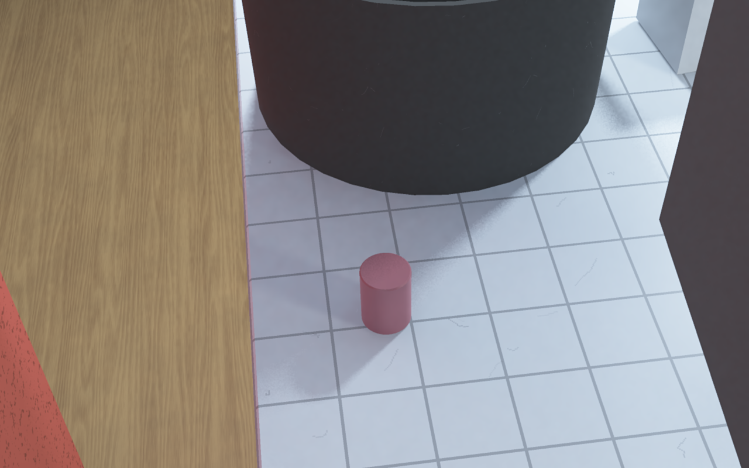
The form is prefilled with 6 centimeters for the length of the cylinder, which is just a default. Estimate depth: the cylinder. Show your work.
True span ≈ 3.7 cm
Edge pixels: (385, 253), (385, 334)
Apparent span = 334 − 253 = 81 px
Focal length ≈ 1020 px
Depth = focal length × true span ÷ apparent span = 1020 × 3.7 ÷ 81 = 46.6 cm
